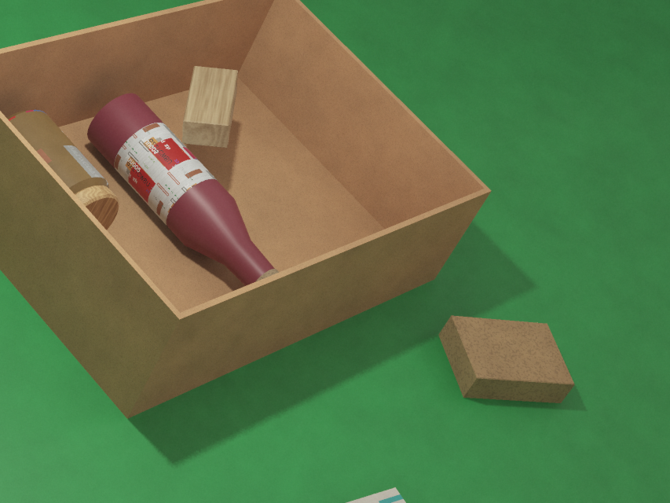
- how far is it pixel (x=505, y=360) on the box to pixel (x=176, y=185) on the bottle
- ~34 centimetres
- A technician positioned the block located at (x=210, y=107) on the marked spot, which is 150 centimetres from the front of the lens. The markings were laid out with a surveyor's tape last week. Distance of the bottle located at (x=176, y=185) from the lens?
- Depth: 146 centimetres.
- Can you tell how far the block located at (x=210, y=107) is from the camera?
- According to the information above, 150 centimetres.
